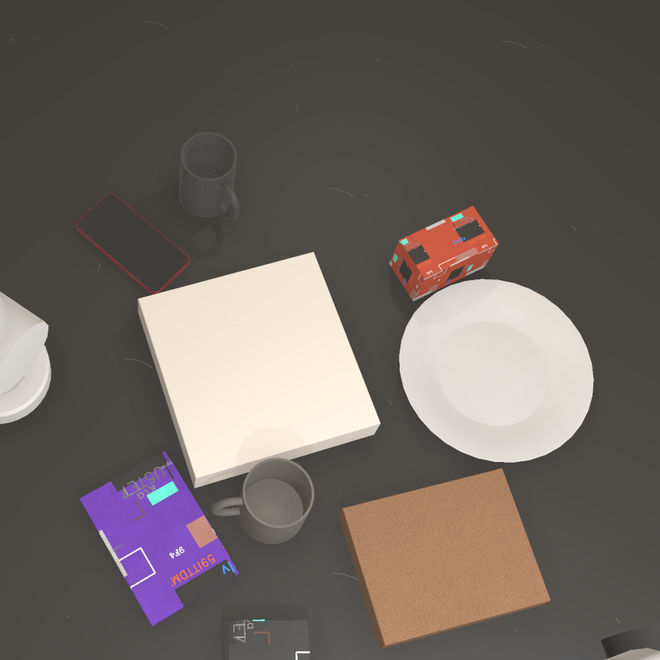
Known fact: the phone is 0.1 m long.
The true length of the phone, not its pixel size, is 0.1 m.
